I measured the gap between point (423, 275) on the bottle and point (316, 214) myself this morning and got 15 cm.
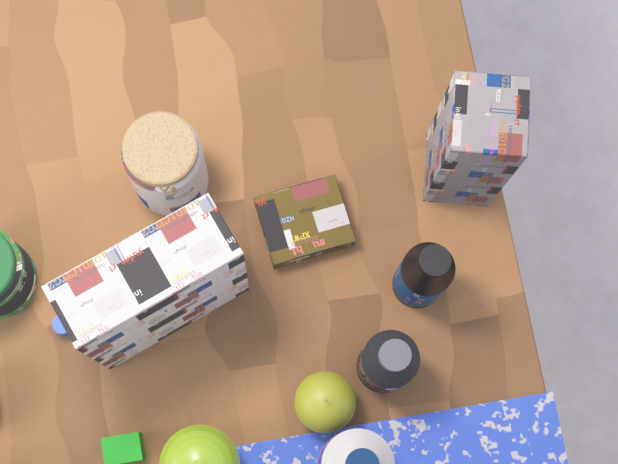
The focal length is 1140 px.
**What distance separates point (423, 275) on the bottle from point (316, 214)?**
The 3D distance between point (423, 275) on the bottle and point (316, 214) comes to 15 cm.

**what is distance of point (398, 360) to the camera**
The distance from the camera to point (398, 360) is 100 cm.

